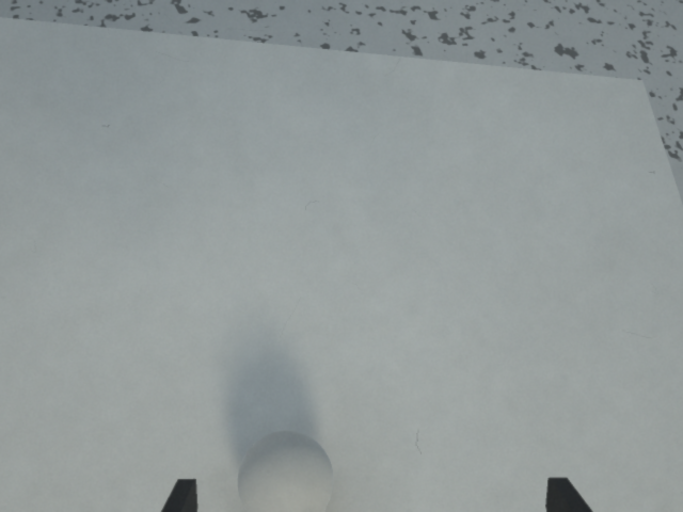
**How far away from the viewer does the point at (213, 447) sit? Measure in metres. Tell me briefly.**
Maybe 0.255 metres.

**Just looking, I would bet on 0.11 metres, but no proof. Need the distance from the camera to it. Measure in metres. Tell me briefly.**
Somewhere near 0.255 metres.

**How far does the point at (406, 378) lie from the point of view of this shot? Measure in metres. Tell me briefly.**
Somewhere near 0.279 metres.

